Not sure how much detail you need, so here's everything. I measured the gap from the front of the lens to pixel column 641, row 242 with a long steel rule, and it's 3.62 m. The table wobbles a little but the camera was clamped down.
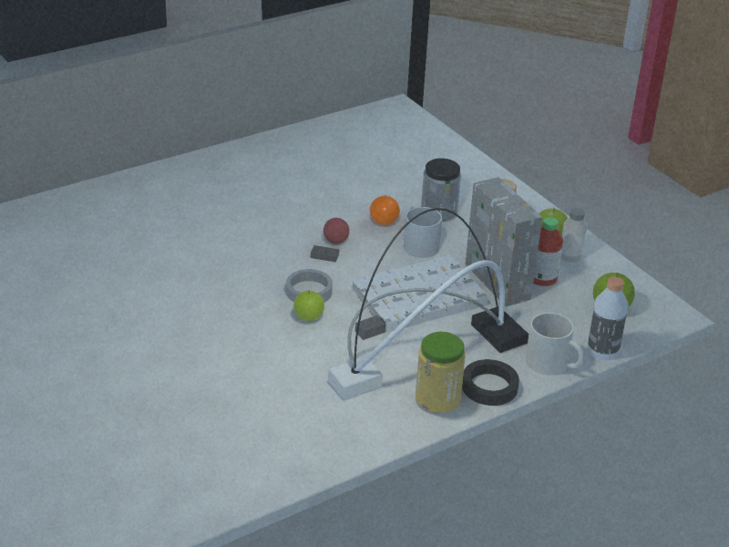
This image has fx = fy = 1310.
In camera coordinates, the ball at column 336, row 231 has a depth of 2.44 m.
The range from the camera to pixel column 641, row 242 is 3.62 m.
